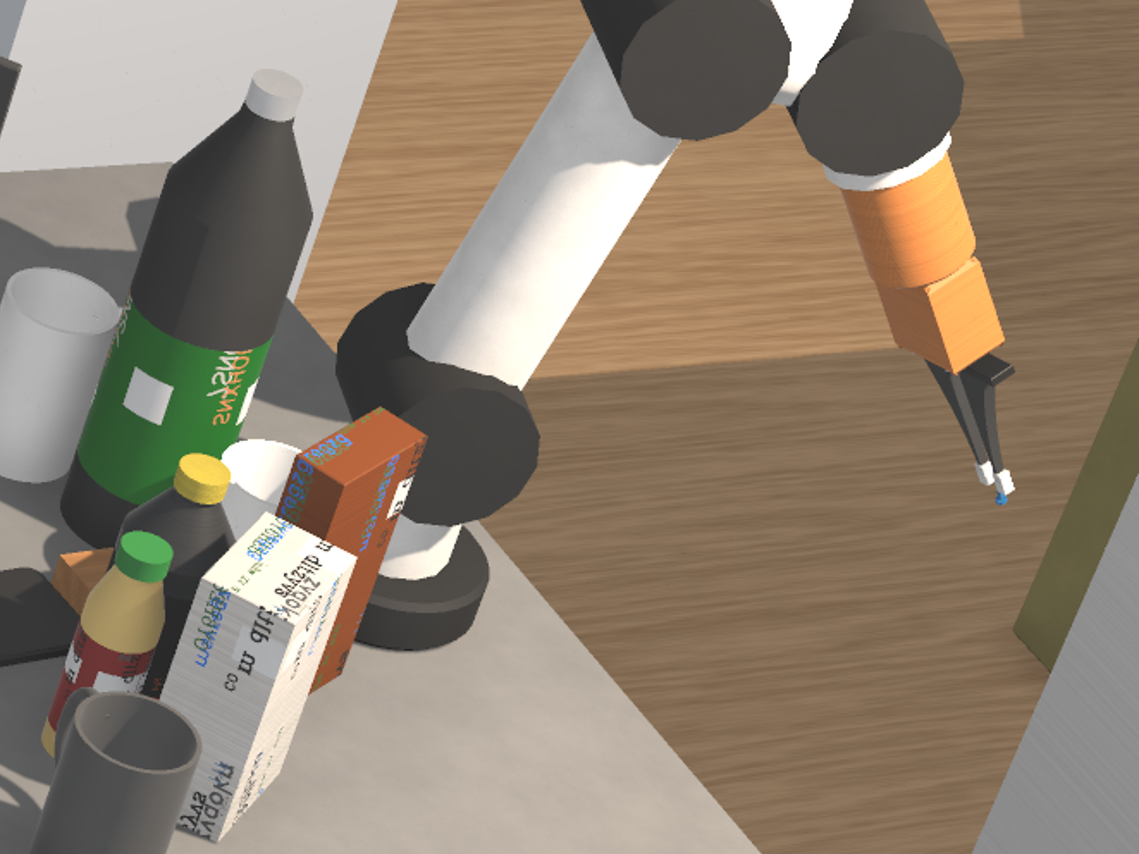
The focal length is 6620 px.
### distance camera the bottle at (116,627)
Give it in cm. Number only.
366

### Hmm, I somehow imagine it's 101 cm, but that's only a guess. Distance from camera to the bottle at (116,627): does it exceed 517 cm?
No.

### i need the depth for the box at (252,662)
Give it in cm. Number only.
363

